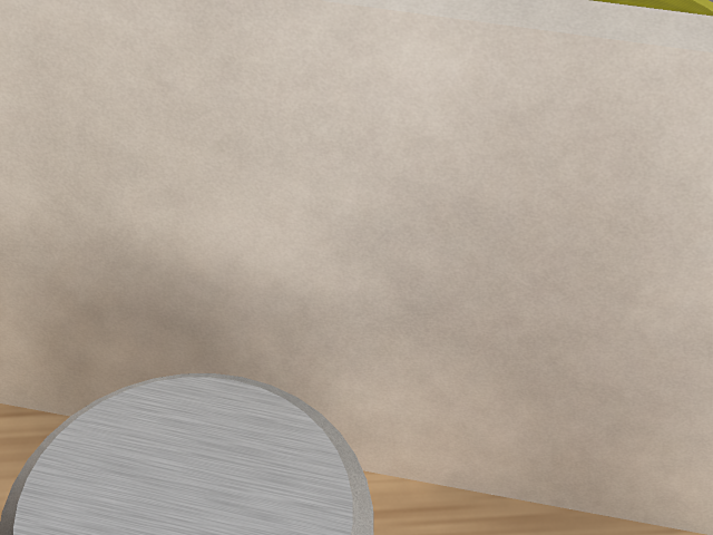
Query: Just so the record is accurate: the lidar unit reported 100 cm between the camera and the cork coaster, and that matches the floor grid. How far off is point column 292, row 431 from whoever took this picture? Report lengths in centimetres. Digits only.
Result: 28.1
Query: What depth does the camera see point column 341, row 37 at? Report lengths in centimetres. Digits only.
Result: 28.3
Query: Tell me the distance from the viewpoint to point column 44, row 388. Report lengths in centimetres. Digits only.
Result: 41
